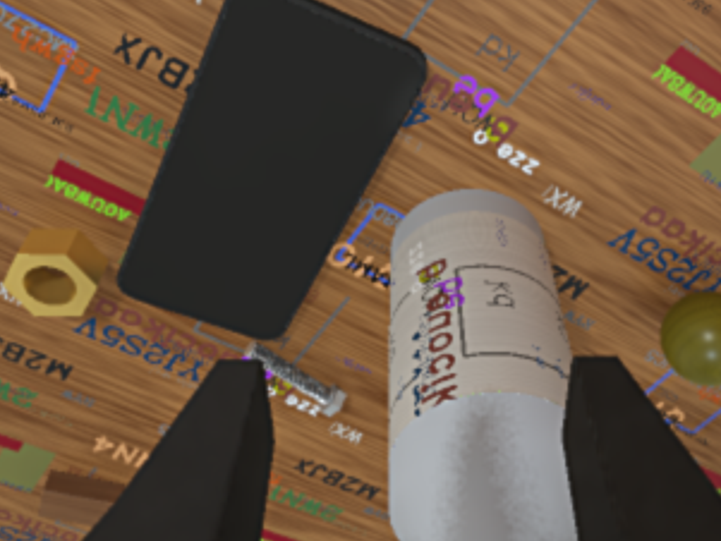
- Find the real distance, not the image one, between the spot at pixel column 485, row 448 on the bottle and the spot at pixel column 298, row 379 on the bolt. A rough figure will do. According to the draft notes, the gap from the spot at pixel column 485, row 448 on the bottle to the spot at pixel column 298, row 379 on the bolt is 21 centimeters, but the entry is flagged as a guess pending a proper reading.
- approx 16 centimeters
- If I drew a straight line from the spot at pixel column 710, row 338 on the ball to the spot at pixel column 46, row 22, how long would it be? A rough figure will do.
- Close to 27 centimeters.
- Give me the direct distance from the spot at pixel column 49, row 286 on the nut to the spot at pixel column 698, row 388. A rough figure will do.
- It's about 29 centimeters.
